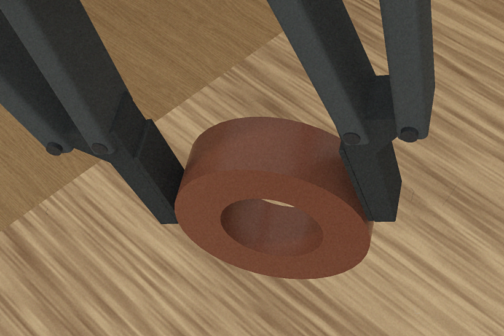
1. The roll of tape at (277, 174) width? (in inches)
2.2 inches
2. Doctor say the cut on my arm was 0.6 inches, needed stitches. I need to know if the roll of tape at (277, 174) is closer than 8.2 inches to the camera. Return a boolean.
False
